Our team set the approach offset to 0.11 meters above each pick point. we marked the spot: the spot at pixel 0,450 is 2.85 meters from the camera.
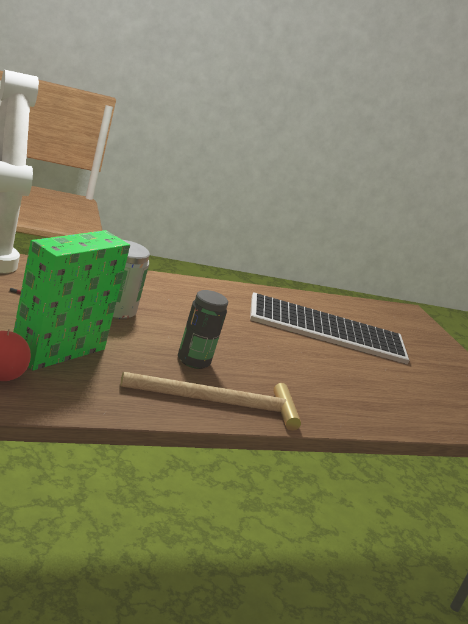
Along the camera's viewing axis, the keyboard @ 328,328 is 2.18 meters out.
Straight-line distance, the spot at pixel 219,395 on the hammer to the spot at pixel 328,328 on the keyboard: 0.58 meters.
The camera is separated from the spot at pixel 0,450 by 2.85 meters.
